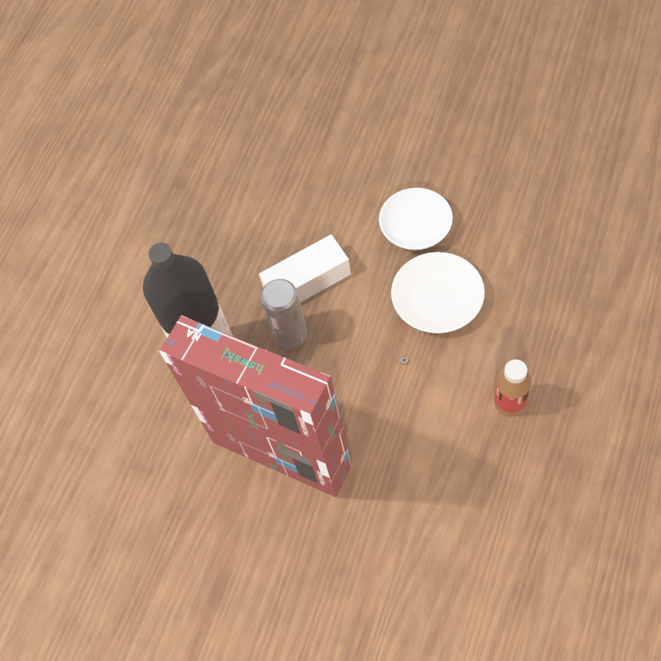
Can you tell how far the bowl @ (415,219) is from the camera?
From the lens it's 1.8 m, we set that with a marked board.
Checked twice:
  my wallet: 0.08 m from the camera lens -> 1.8 m
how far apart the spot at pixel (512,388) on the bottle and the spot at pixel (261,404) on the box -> Around 0.435 m
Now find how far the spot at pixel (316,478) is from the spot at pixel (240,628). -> Around 0.26 m
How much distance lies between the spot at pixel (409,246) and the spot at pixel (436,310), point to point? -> Around 0.14 m
